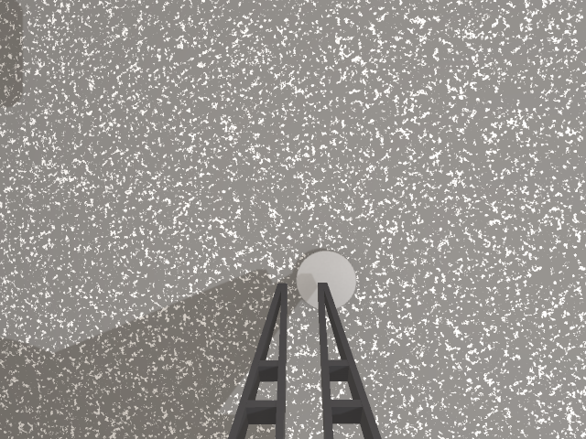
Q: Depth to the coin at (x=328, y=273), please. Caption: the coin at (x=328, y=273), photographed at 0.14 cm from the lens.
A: That 0.14 cm doesn't fit this picture. I'd estimate 0.138 m.
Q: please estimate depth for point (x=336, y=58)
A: ~0.139 m
